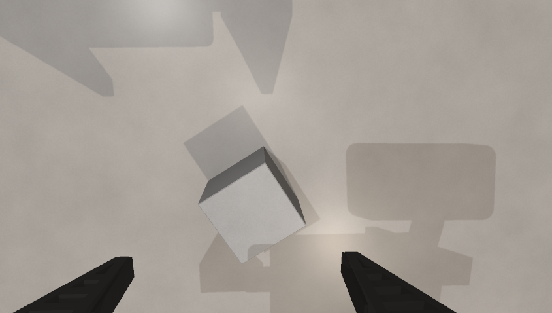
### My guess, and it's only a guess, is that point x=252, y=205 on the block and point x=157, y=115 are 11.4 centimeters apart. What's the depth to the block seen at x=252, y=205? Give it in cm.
19.6 centimeters

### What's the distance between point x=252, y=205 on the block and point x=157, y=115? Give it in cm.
8.6 centimeters

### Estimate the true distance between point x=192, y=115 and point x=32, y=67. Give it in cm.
9.8 centimeters

